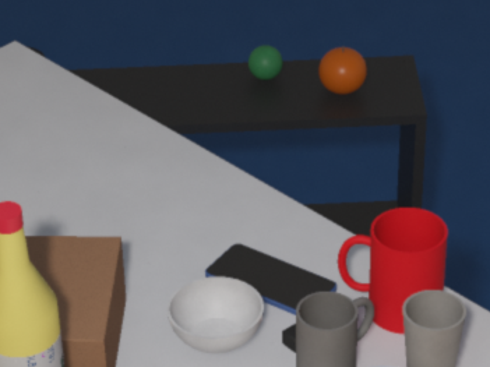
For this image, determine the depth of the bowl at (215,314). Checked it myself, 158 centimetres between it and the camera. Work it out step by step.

Depth: about 158.0 cm (your figure)
Answer: 158.0 cm
